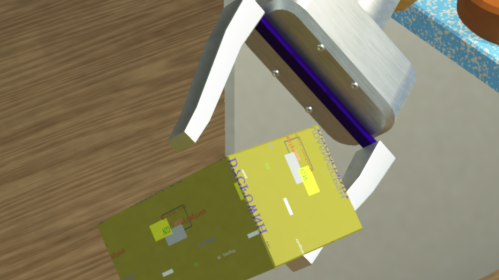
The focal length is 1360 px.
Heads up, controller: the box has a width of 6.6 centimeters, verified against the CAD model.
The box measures 6.6 centimeters across.
